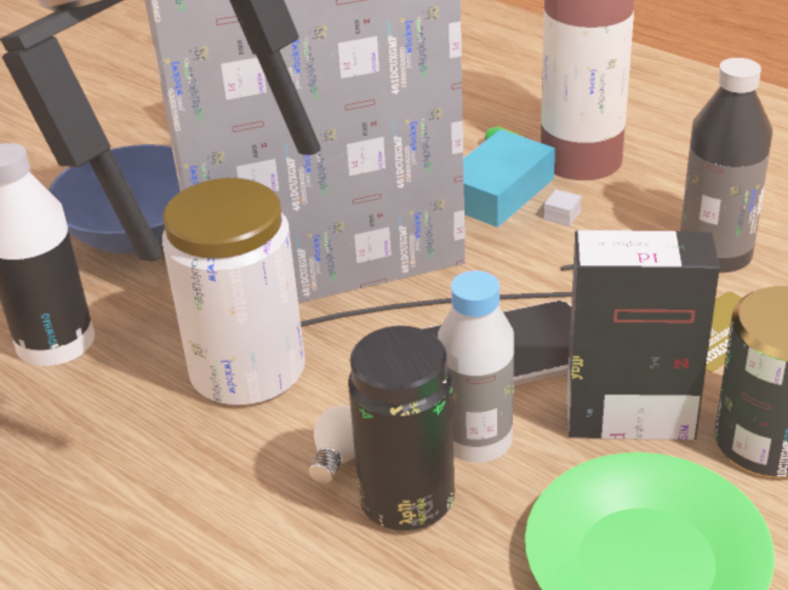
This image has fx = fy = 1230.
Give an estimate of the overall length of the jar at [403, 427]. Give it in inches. ~5.2 inches
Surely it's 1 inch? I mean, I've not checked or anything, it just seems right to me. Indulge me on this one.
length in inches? ~5.2 inches
